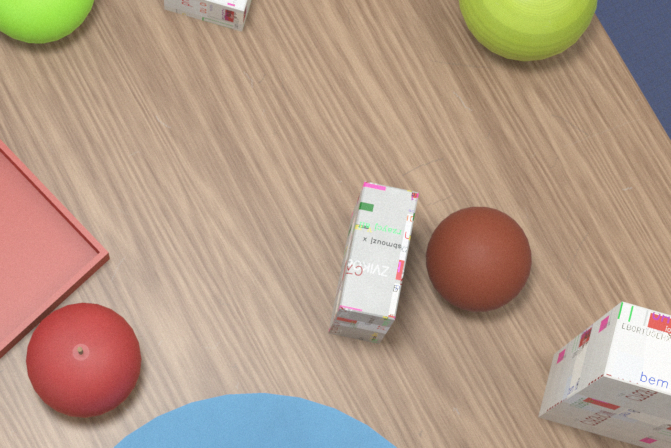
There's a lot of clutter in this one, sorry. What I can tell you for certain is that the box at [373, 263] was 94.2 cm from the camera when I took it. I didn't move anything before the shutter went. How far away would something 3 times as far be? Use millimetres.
2826 millimeters.

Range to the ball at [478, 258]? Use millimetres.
972 millimeters.

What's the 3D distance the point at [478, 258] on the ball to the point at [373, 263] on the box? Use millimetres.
63 millimeters.

